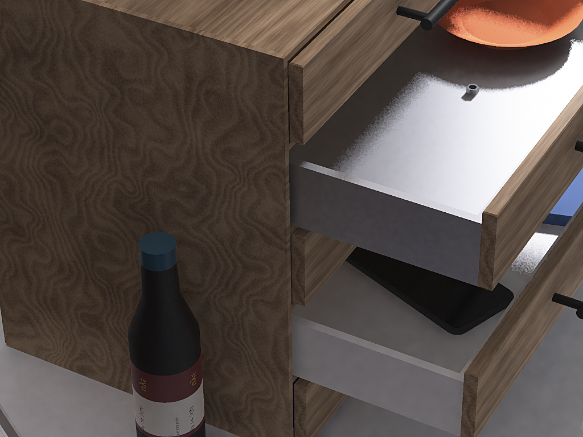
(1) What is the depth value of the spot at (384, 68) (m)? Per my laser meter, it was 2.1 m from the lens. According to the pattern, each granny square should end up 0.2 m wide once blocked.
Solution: It's 2.1 m away.
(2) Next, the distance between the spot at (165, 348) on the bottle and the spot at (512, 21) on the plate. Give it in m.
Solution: It comes to 0.6 m.
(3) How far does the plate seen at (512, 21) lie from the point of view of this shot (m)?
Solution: The depth is 2.2 m.
